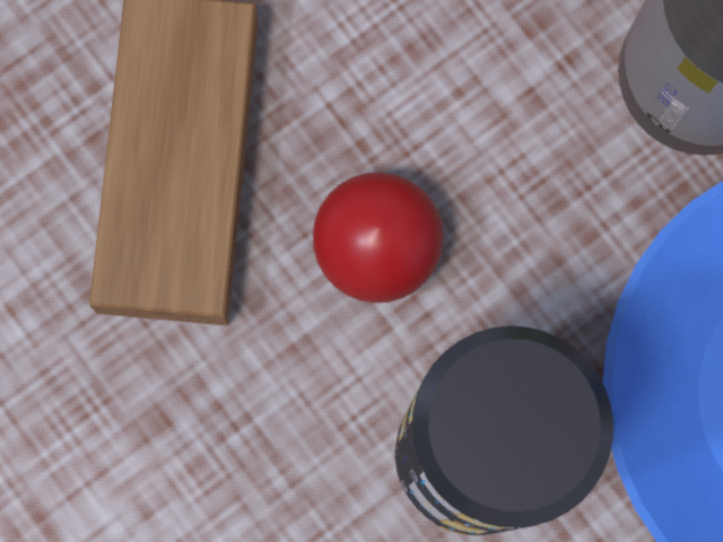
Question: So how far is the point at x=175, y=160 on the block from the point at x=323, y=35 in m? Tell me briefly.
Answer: Around 0.073 m, point to point.

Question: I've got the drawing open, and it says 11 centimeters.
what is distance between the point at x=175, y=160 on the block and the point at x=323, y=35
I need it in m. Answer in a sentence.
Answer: The answer is 0.11 m.

